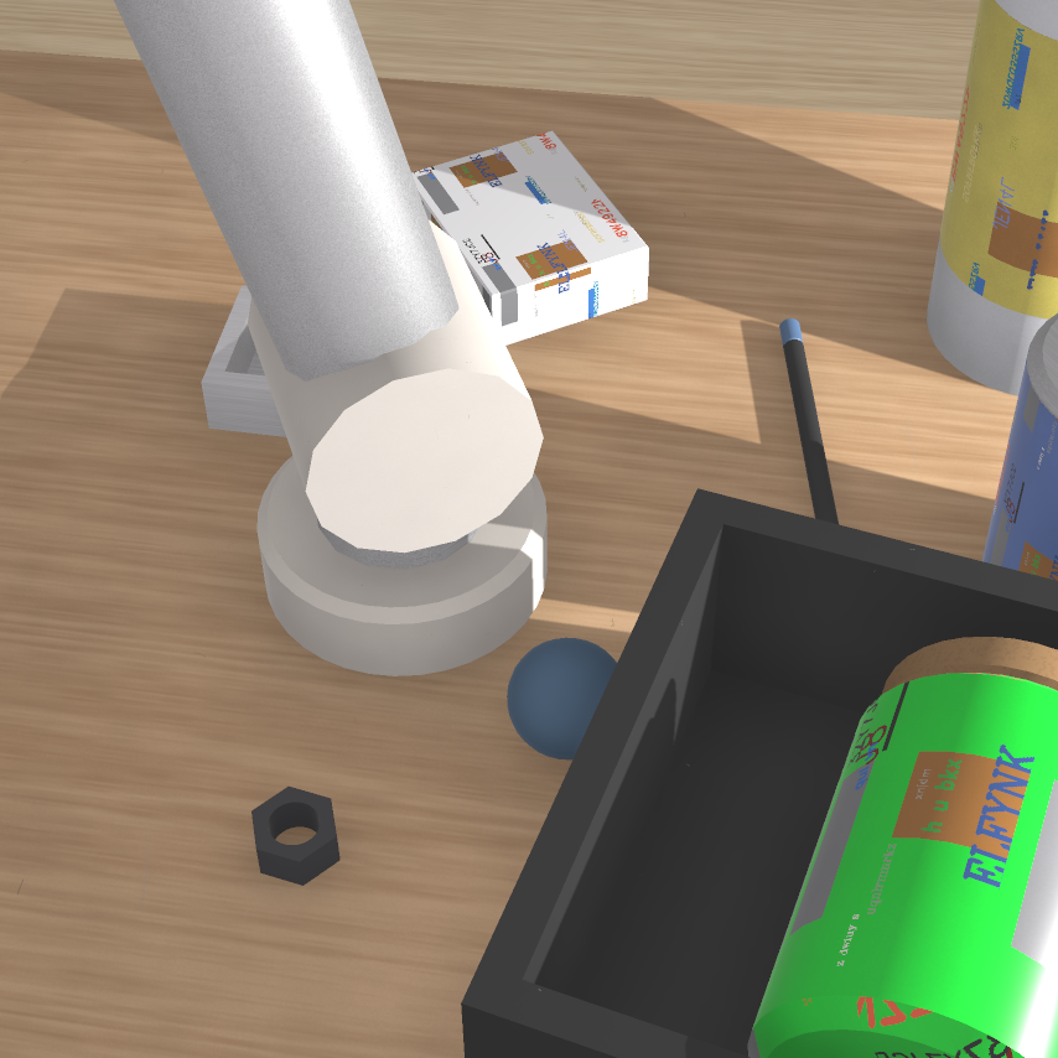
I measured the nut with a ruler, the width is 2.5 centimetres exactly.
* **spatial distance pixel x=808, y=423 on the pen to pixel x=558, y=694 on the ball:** 18.3 centimetres
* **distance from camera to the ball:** 65.4 centimetres
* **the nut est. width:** 2.5 centimetres
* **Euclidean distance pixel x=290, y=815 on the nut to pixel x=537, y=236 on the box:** 28.2 centimetres
